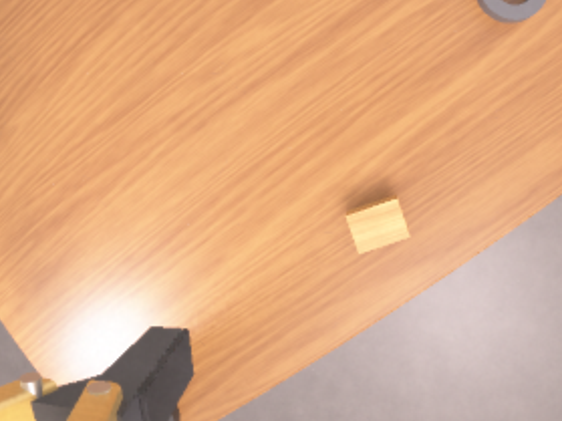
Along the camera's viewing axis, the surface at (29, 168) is 0.483 meters out.
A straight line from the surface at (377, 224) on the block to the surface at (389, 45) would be 0.137 meters long.
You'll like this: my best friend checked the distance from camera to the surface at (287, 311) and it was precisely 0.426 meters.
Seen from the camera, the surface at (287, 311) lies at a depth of 0.426 meters.
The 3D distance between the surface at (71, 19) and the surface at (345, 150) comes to 0.241 meters.
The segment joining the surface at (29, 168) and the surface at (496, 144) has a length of 0.369 meters.
